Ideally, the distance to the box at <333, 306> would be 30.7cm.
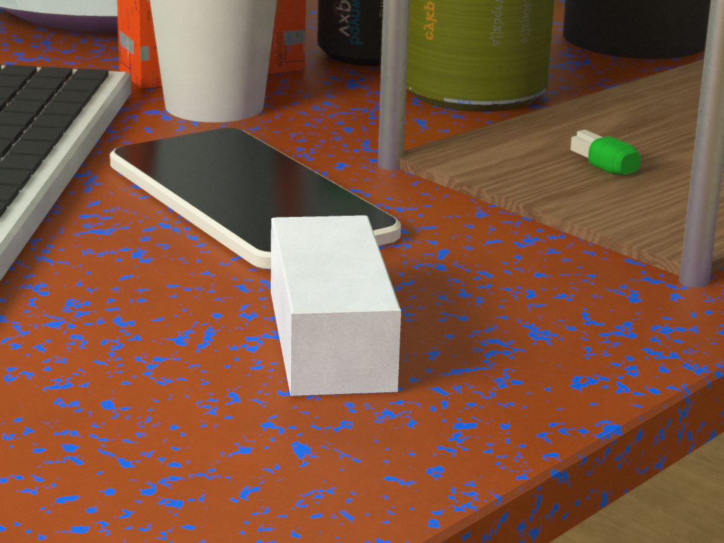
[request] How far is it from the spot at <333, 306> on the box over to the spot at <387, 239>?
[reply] 13.7cm.
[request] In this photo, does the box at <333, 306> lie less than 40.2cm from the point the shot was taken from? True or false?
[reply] False.
